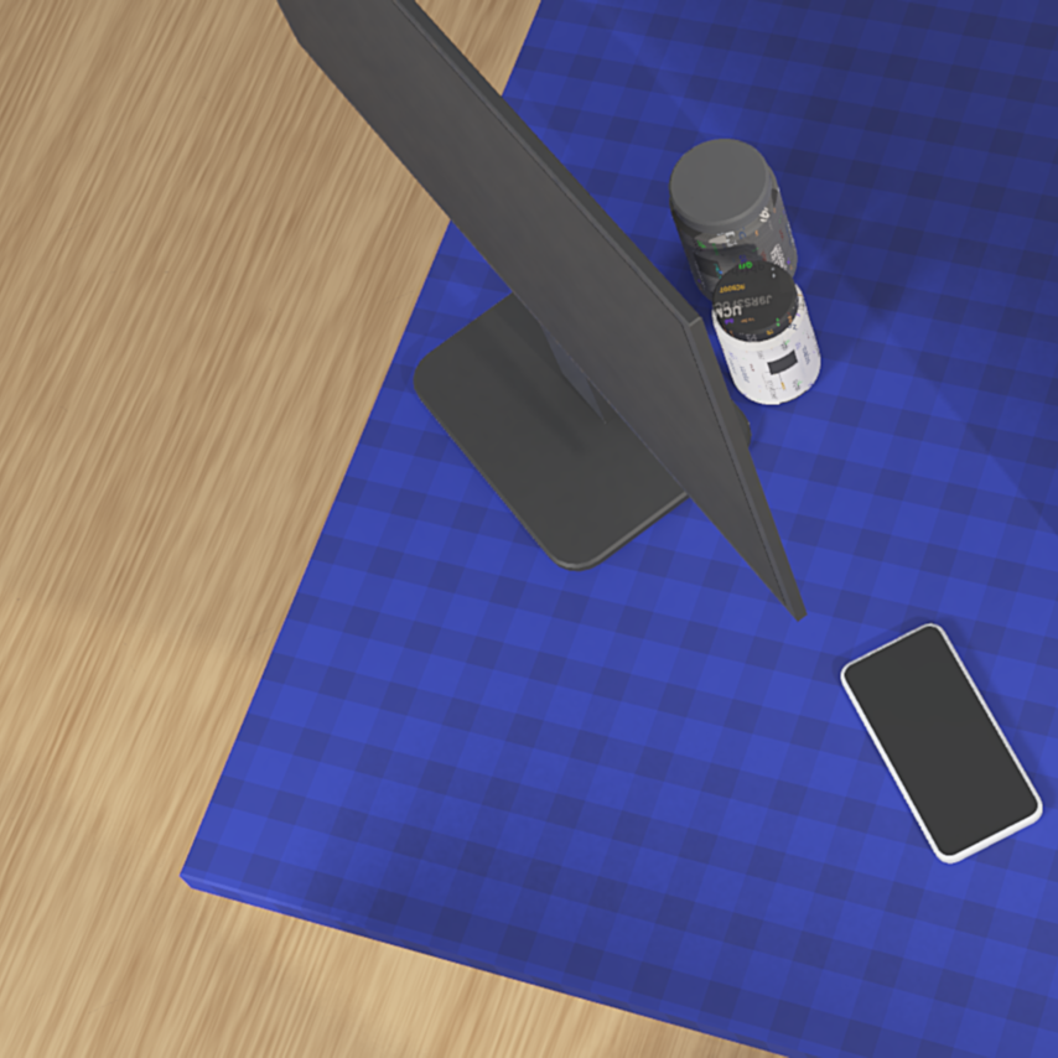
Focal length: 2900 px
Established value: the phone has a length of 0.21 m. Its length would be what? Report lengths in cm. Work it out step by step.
Physical size = 21.0 cm (given)
No estimate is needed, so the answer is 21.0 cm.
